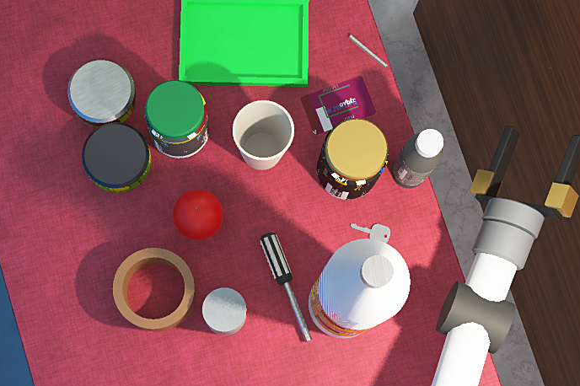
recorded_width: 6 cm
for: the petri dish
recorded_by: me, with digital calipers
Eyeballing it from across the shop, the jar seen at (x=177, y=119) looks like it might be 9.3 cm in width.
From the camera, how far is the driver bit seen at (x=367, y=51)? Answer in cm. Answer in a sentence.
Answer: It's 124.6 cm away.
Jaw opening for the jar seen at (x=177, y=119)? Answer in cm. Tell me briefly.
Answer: Around 7.2 cm, I'd say.
